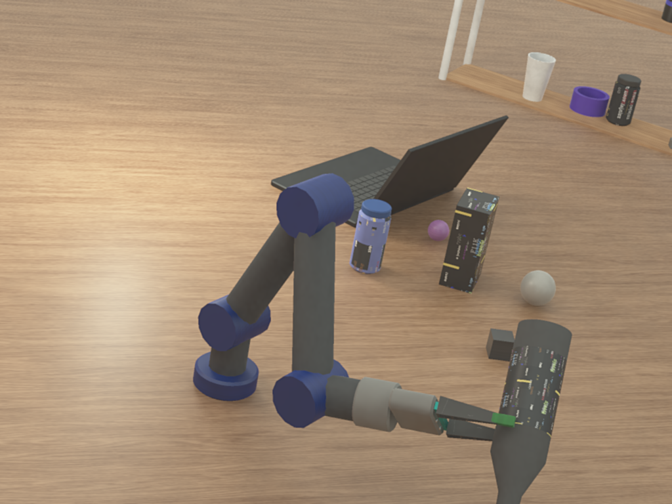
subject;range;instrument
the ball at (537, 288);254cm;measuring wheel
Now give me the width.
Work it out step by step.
Distance = 254.0 cm (from the question)
Edge pixels: (520, 288), (555, 288)
Size in pixels = 555 - 520 = 35 px
Focal length: about 1400 px
Real size = distance * size in pixels / focal length = 254.0 * 35 / 1400 = 6.3 cm
